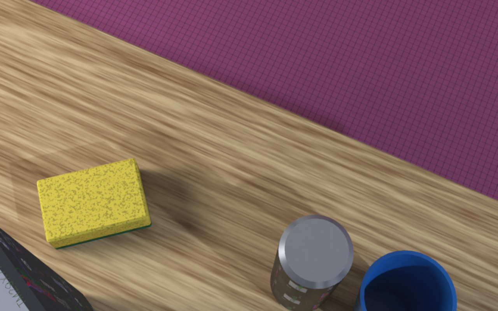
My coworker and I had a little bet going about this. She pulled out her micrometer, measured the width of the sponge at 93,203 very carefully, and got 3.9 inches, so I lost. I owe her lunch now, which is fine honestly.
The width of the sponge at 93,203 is 3.9 inches.
